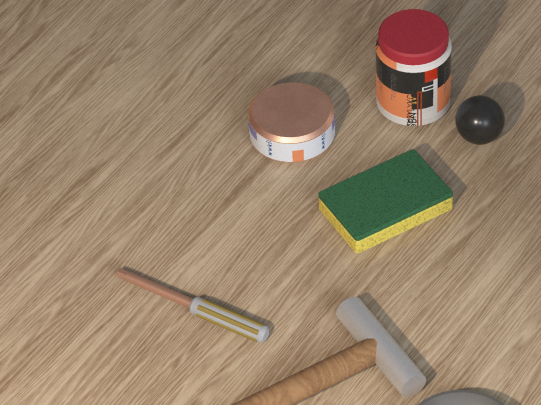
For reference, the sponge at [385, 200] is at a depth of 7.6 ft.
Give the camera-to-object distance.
7.6 ft
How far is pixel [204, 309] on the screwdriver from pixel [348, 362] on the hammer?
0.5 ft
